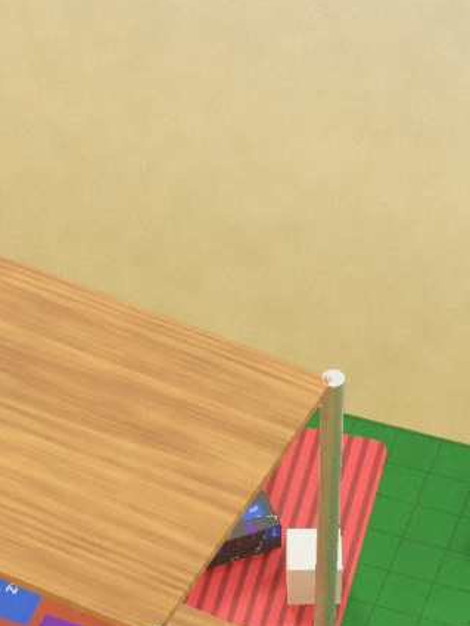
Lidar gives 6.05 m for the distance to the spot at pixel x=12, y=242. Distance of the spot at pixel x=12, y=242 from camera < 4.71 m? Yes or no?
No.
